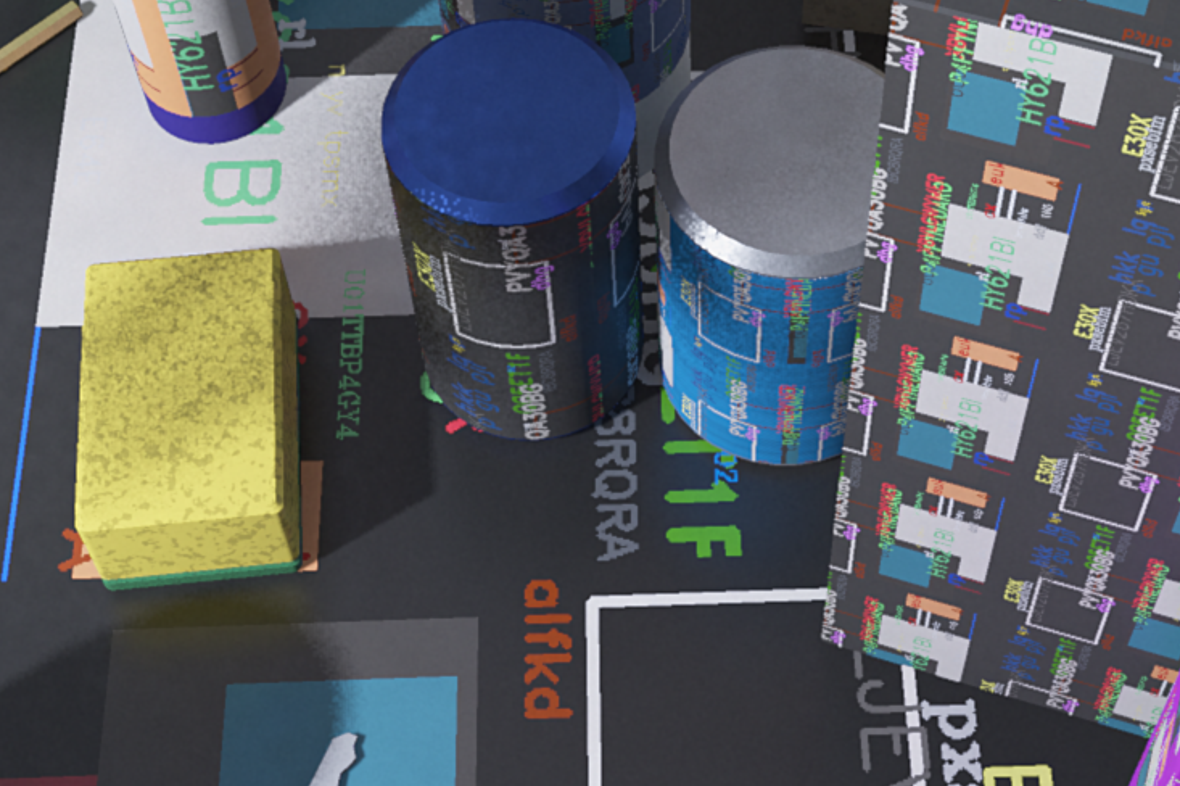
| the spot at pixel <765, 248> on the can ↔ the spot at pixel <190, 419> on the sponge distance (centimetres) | 17.2 |
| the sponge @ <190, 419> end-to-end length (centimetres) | 9.3 |
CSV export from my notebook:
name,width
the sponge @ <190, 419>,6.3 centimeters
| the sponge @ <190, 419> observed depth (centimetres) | 68.1 |
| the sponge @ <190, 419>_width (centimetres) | 6.3 |
